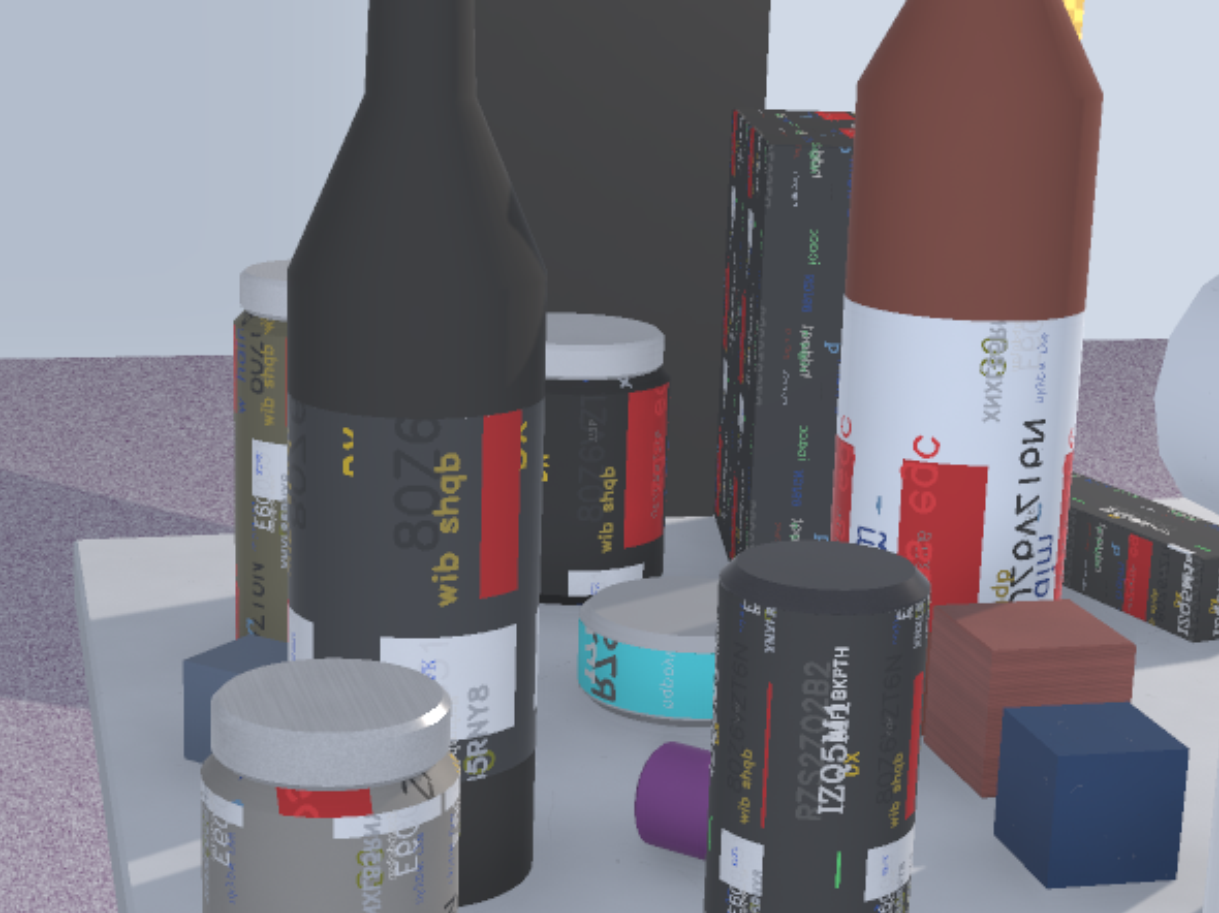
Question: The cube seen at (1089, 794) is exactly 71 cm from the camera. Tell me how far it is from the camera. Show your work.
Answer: Distance = 71.0 cm (as stated)
There's nothing to calculate: the depth is 71.0 cm.
